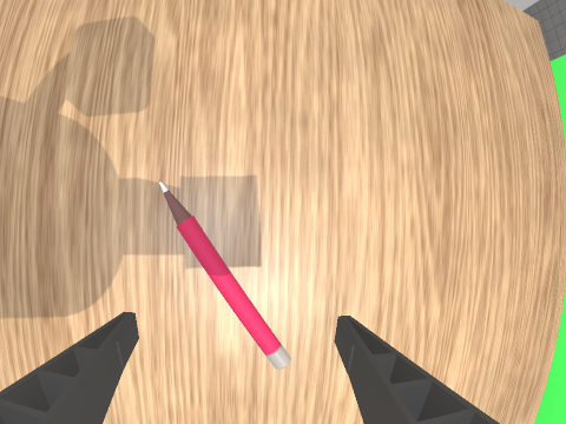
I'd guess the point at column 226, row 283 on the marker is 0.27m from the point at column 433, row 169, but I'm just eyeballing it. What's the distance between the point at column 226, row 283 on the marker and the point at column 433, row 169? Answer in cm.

17.3 cm.

